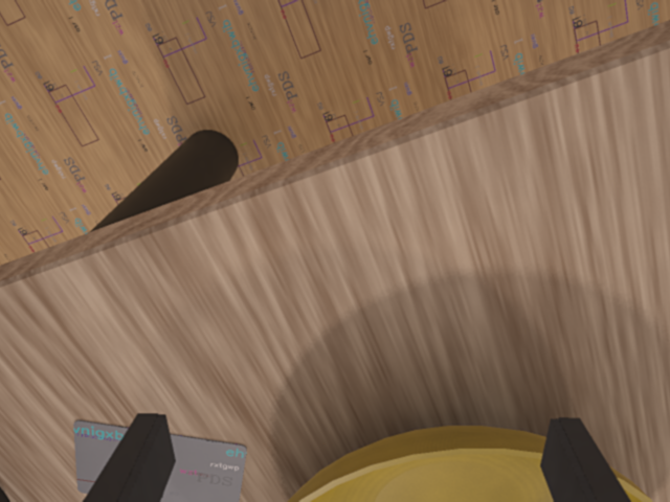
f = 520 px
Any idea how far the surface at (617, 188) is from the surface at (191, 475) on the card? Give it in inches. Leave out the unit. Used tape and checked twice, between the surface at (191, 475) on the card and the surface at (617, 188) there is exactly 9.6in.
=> 9.6
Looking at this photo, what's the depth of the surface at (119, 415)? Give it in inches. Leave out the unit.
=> 10.2
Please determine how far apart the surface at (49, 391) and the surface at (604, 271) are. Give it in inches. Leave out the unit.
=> 10.1
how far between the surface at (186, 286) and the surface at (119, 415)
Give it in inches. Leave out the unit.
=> 3.4
